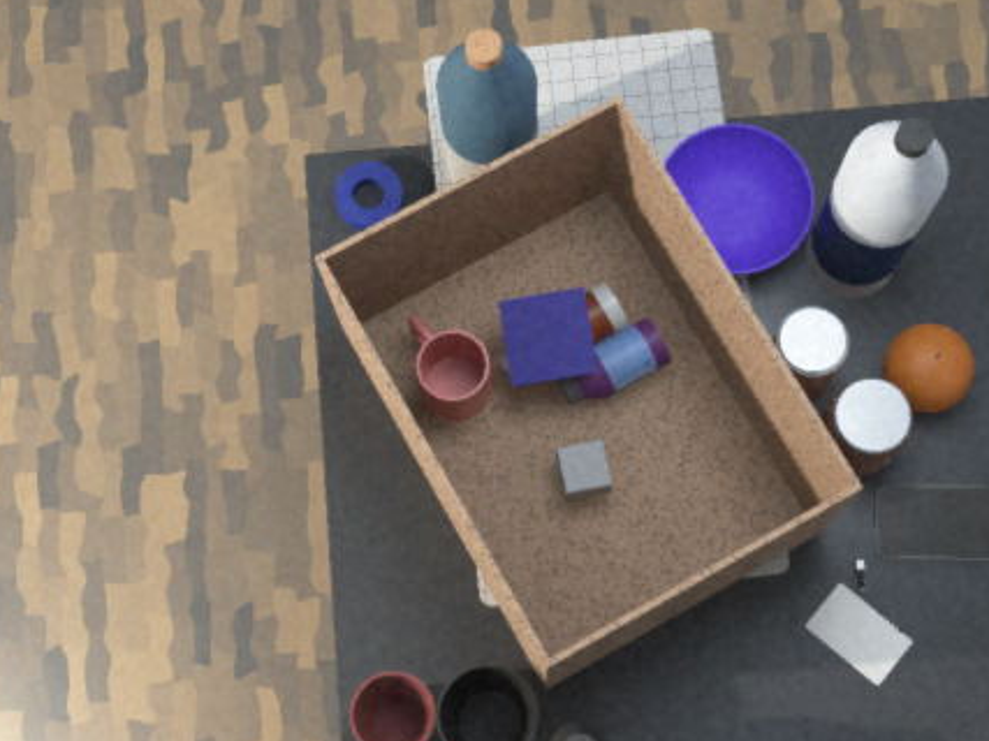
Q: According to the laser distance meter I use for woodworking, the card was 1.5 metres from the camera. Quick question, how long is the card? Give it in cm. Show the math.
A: Distance ~ 150.0 cm, as given
Opposite edges: (822, 604), (896, 664)
Size in pixels = sqrt((896 - 822)**2 + (664 - 604)**2) = 95 px
Focal length ~ 1770 px
Real size = distance * size in pixels / focal length = 150.0 * 95 / 1770 = 8.1 cm
